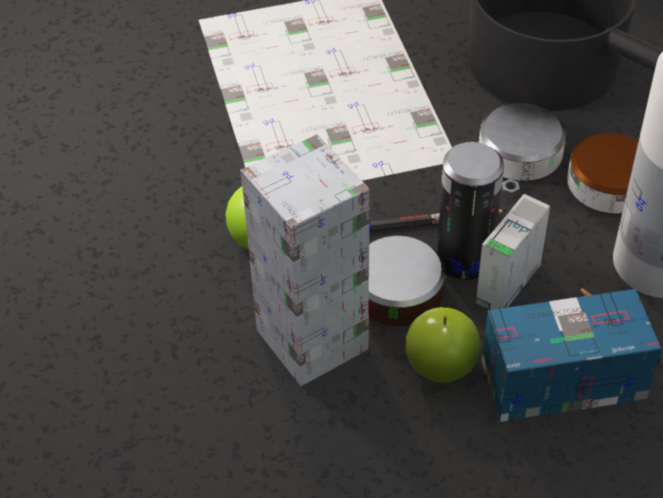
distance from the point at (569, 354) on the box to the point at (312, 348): 215 millimeters.
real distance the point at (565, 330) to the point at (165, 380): 349 millimeters.
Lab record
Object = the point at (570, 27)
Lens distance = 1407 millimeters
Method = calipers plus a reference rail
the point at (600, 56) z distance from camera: 1280 millimeters.
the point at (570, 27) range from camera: 1407 millimeters.
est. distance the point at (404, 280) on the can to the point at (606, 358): 200 millimeters.
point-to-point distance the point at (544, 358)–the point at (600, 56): 399 millimeters.
